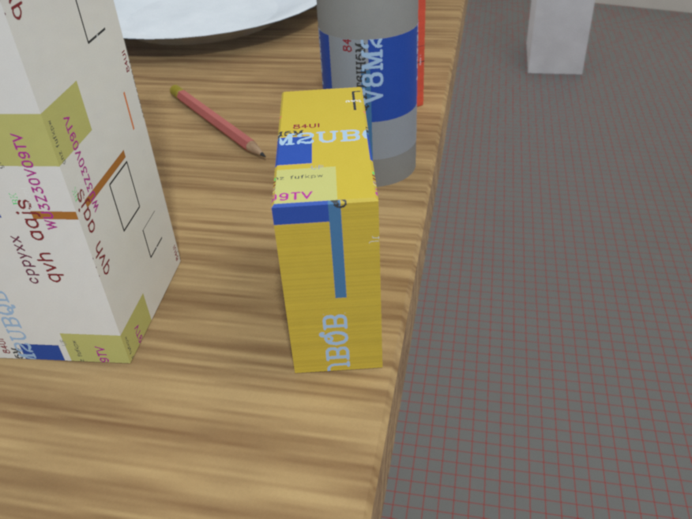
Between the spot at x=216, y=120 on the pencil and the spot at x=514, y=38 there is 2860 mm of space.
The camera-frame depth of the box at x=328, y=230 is 242 mm.
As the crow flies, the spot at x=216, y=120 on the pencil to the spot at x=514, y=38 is 2860 mm.
